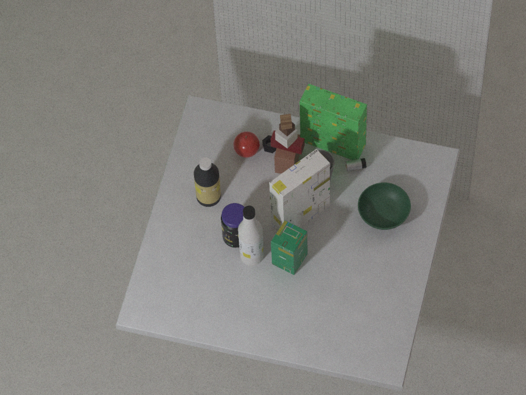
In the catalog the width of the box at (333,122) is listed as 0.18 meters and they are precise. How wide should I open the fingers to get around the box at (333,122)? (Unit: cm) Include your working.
Physical span: about 18.0 cm (as stated)
There's nothing to calculate: the width is 18.0 cm.
